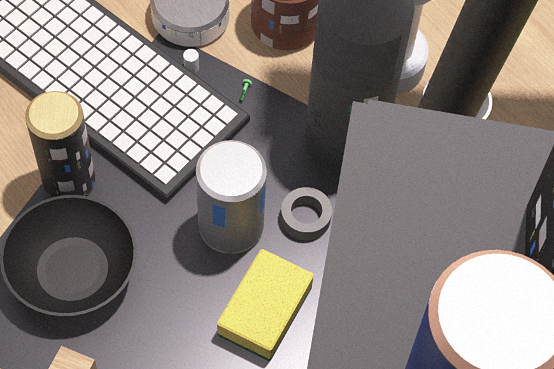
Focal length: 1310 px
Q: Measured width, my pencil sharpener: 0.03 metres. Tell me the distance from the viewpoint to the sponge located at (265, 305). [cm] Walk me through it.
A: Physical span: about 6.3 cm
Endpoints: (236, 288), (293, 320)
Apparent span = sqrt((293 - 236)^2 + (320 - 288)^2) = 65 px
Distance from the camera = focal length * physical span / apparent span = 1310 * 6.3 / 65 = 127.0 cm
